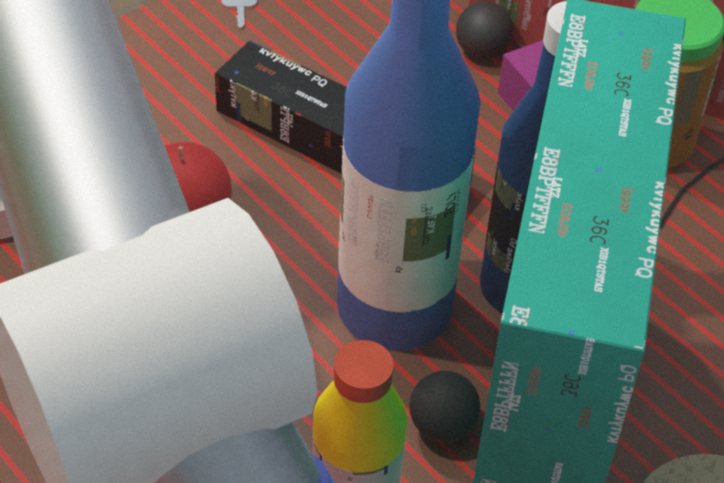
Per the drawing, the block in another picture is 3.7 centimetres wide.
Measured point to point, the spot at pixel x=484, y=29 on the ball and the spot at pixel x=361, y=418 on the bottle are 42.7 centimetres apart.
